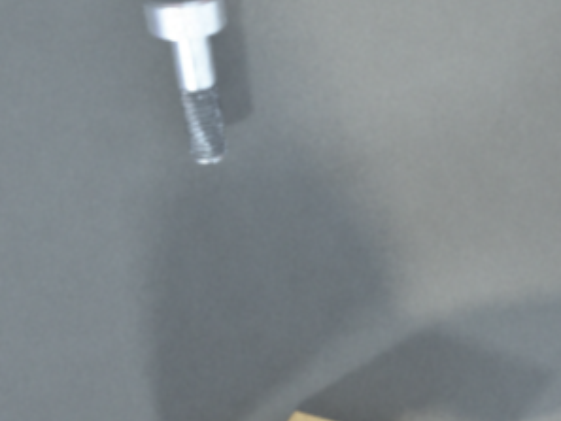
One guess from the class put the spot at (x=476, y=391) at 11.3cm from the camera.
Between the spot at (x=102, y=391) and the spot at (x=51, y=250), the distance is 2.8cm.
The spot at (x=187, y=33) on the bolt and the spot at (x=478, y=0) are 4.1cm apart.
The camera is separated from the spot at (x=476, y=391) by 15.6cm.
